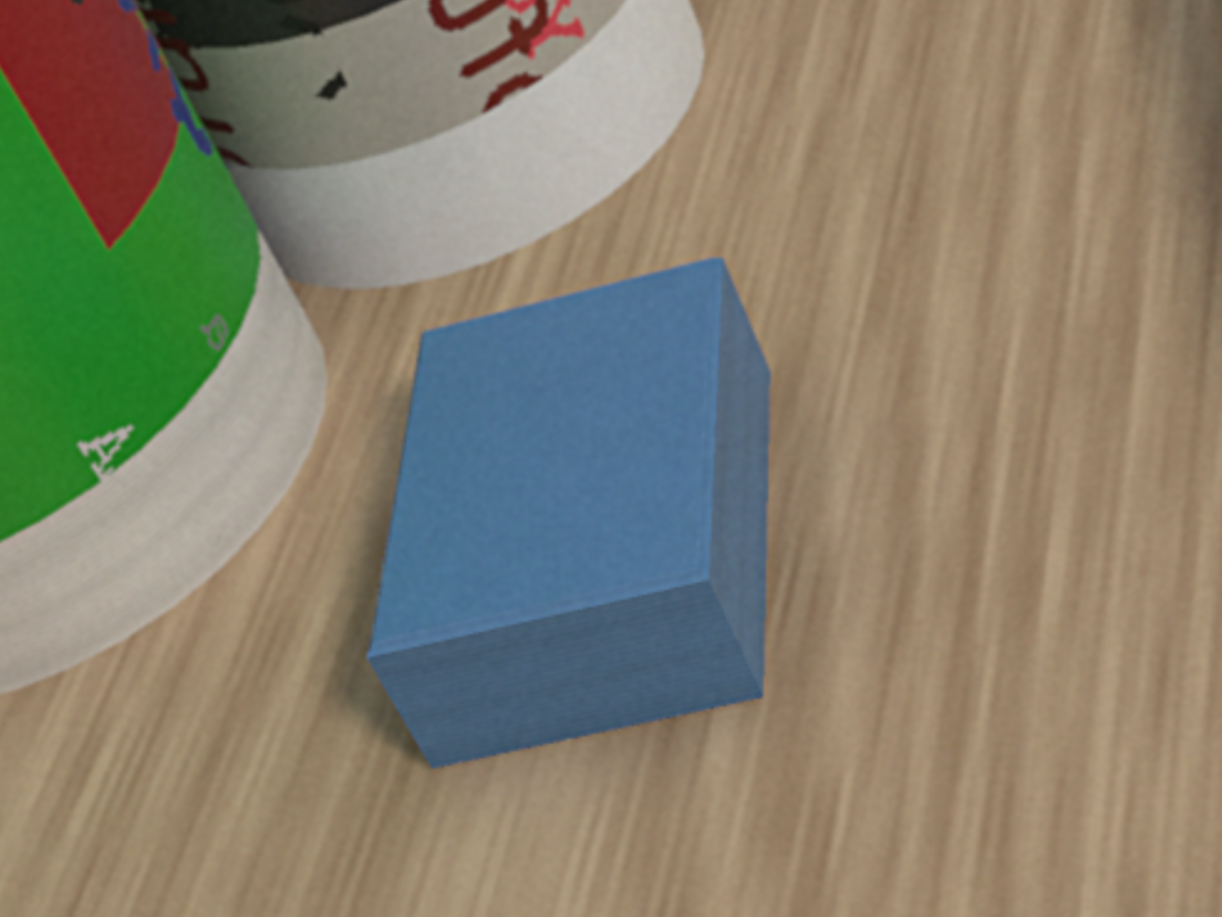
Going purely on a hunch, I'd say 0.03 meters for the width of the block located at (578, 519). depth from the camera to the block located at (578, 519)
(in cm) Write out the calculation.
Real size ≈ 3.2 cm
Edges: (386, 553), (766, 471)
Apparent size = sqrt((766 - 386)^2 + (553 - 471)^2) = 389 px
Focal length ≈ 2840 px
Depth = focal length * real size / apparent size = 2840 * 3.2 / 389 = 23.4 cm
